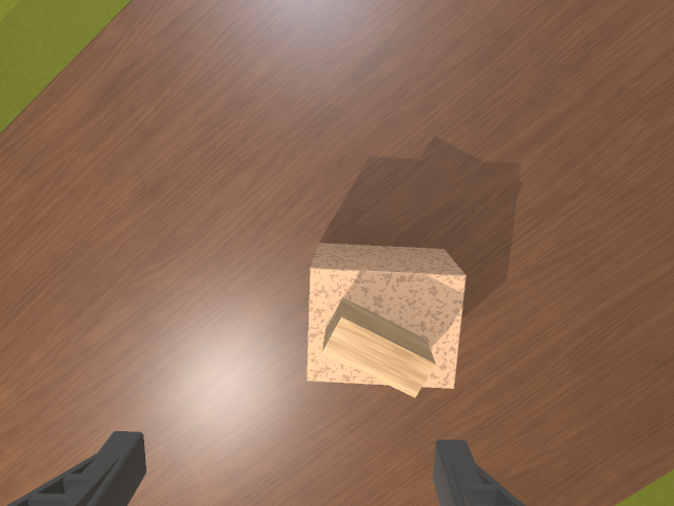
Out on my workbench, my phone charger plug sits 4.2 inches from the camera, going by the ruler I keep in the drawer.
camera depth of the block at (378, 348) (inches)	13
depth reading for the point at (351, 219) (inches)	17.6
